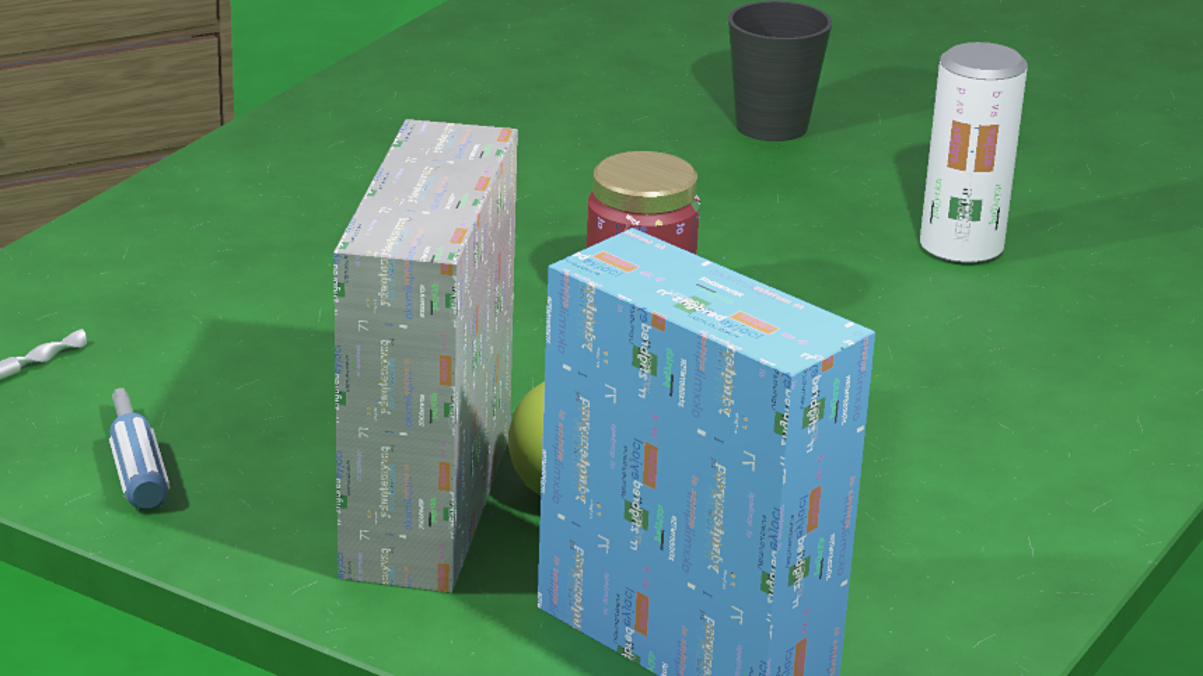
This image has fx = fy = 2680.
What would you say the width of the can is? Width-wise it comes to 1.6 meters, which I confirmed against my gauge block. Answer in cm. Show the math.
1.6 meters can't be right, so I'll go by the picture.
Distance from the camera ≈ 167.9 cm
Edge pixels: (930, 148), (1014, 159)
Apparent size = √((1014 − 930)² + (159 − 148)²) = 85 px
Actual size = distance from the camera × apparent size / focal length = 167.9 × 85 / 2680 = 5.3 cm
